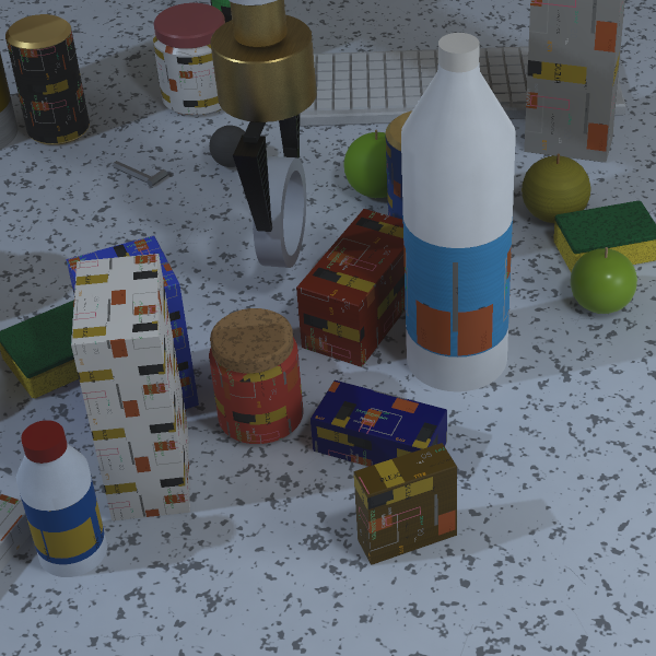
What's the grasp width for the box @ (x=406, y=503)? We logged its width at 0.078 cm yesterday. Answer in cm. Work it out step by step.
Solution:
0.078 cm can't be right, so I'll go by the picture.
Distance ≈ 106.5 cm
Endpoints: (357, 520), (456, 486)
Apparent size = √((456 − 357)² + (520 − 486)²) = 105 px
Focal length ≈ 1440 px
Real size = distance × apparent size ÷ focal length = 106.5 × 105 ÷ 1440 = 7.8 cm
